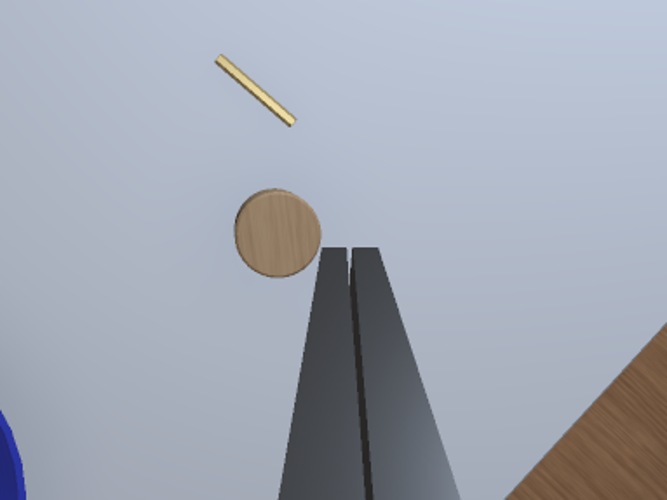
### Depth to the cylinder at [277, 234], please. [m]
0.289 m

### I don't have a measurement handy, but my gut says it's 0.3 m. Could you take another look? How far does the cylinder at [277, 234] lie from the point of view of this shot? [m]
0.289 m

